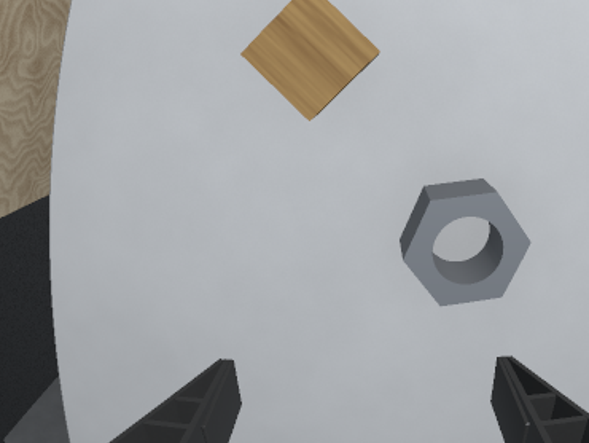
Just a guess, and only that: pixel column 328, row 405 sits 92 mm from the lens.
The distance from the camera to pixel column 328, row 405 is 202 mm.
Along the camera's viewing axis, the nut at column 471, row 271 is 162 mm out.
